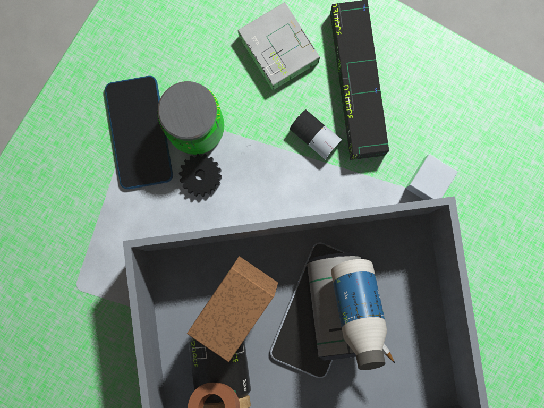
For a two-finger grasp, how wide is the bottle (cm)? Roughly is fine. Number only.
5

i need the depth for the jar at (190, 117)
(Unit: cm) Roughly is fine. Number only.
91

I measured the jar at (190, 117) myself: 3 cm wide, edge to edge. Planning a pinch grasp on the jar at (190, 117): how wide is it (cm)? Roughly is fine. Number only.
3

